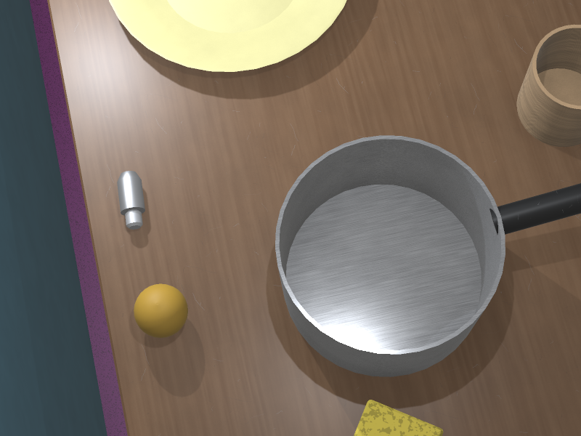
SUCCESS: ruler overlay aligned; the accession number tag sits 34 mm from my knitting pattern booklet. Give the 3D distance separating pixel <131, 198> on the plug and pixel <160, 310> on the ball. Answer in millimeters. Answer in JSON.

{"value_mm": 107}

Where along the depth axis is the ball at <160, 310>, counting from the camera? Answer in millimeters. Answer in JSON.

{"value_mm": 895}

